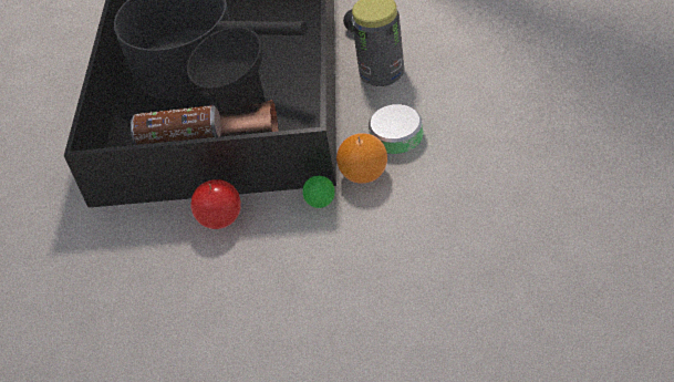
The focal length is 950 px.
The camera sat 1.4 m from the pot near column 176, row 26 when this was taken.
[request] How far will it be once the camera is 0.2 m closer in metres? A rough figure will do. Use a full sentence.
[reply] Going by the figure you gave, it's 1.2 m.
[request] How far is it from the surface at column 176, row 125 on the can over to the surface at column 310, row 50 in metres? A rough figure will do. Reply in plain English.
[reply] Straight-line distance, the surface at column 176, row 125 on the can to the surface at column 310, row 50: 0.3 m.
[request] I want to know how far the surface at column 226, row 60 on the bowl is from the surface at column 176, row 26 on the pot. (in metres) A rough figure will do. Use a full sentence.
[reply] The surface at column 226, row 60 on the bowl and the surface at column 176, row 26 on the pot are 0.2 m apart.
